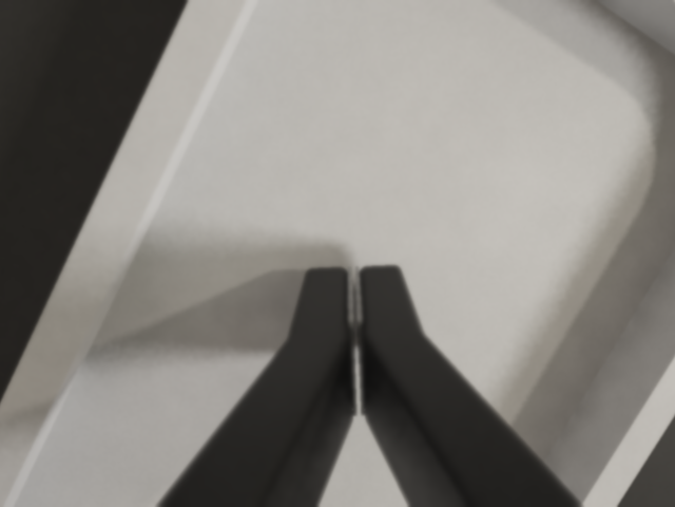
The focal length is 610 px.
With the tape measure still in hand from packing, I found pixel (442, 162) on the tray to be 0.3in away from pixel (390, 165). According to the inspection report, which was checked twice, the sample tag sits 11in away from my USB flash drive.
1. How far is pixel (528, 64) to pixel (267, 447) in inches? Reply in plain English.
2.5in
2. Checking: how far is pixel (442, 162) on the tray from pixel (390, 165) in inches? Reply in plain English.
It comes to 0.3in.
